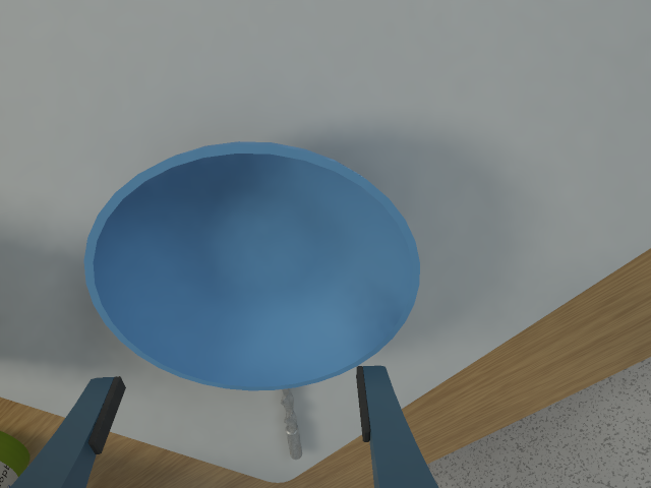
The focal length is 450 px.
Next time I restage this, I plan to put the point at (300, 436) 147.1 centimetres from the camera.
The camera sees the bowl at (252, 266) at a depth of 19.9 centimetres.
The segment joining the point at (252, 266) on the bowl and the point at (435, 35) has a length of 11.6 centimetres.
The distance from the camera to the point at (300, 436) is 29.5 centimetres.
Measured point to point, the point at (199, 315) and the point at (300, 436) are 13.4 centimetres apart.
